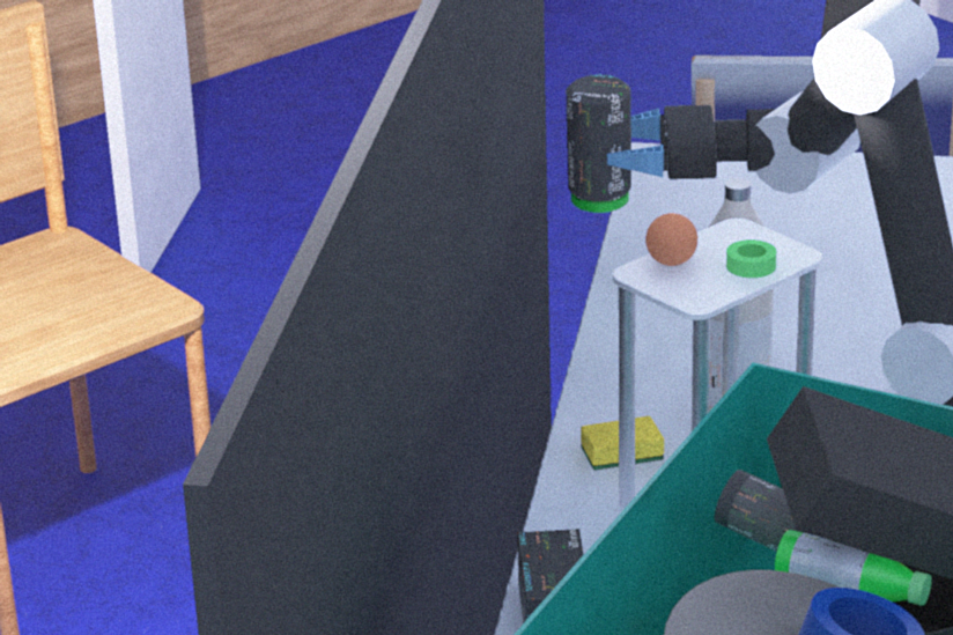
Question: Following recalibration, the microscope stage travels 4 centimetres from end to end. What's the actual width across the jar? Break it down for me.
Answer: Depth ≈ 315.0 cm
Edges: (567, 144), (630, 144)
Apparent span = 630 − 567 = 63 px
Focal length ≈ 2600 px
Actual span = depth × apparent span ÷ focal length = 315.0 × 63 ÷ 2600 = 7.6 cm
